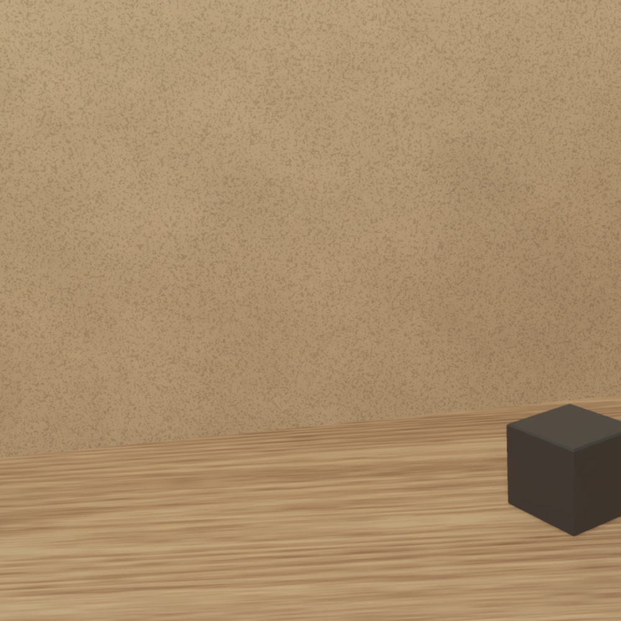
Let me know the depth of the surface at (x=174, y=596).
about 29.3 cm
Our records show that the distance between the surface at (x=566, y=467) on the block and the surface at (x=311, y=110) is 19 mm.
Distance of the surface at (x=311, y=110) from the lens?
about 39.8 cm
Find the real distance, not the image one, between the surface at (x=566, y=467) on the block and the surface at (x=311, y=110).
Roughly 19.3 cm. The 19 mm figure must have the wrong number or unit.
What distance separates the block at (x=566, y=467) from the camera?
about 30.8 cm
